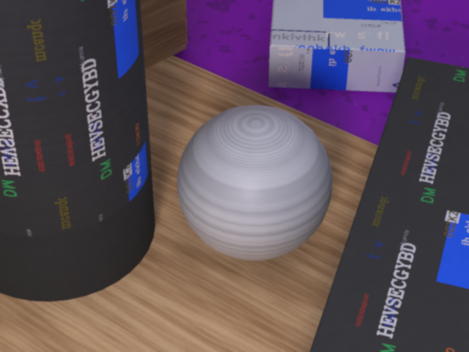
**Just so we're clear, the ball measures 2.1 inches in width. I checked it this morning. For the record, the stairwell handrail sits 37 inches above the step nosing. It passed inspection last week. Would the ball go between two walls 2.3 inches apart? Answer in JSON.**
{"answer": true}

